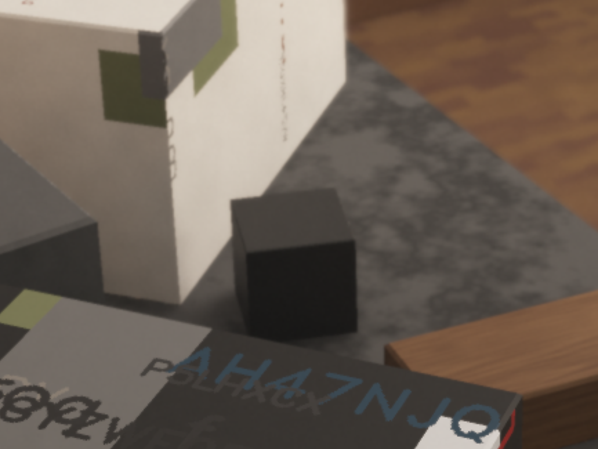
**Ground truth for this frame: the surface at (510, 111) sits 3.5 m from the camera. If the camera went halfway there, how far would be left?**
1.75 m

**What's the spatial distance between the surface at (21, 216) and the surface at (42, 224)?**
0.008 m

